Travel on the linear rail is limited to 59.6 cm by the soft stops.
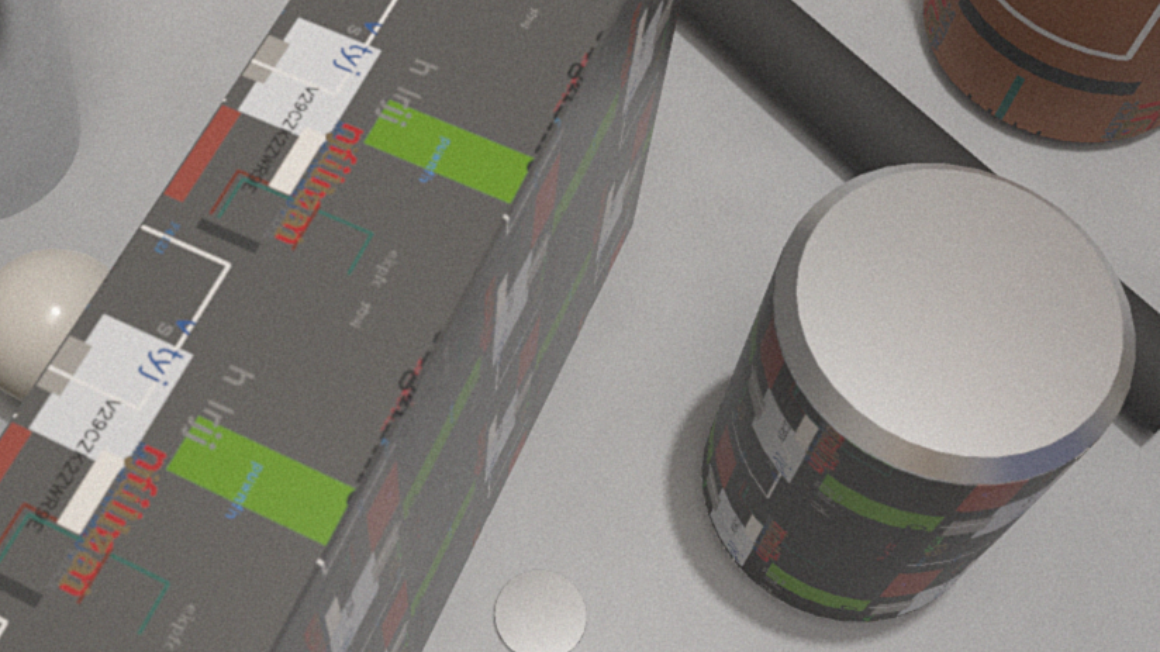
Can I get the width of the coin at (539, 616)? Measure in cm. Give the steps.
Depth: about 39.4 cm
Endpoints: (507, 583), (573, 649)
Size in pixels = sqrt((573 - 507)^2 + (649 - 583)^2) = 93 px
Focal length: about 1540 px
Real size = depth * size in pixels / focal length = 39.4 * 93 / 1540 = 2.4 cm
